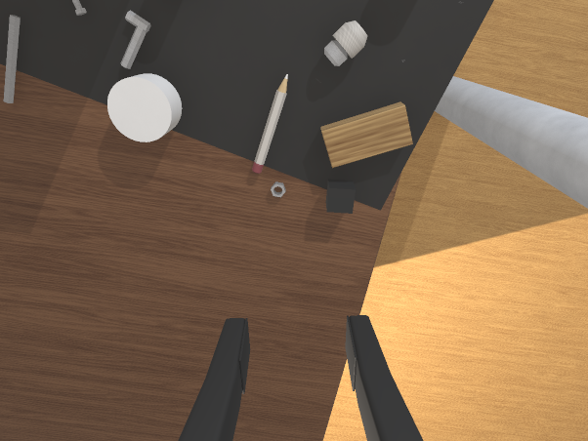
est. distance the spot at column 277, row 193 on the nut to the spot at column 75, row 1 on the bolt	23.1 centimeters
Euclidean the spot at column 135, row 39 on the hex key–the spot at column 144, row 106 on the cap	5.6 centimeters
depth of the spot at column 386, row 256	120.4 centimeters
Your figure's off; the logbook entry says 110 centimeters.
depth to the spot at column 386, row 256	110 centimeters
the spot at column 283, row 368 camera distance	45.4 centimeters
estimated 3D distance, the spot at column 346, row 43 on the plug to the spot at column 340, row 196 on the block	11.9 centimeters
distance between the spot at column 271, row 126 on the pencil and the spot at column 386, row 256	84.1 centimeters
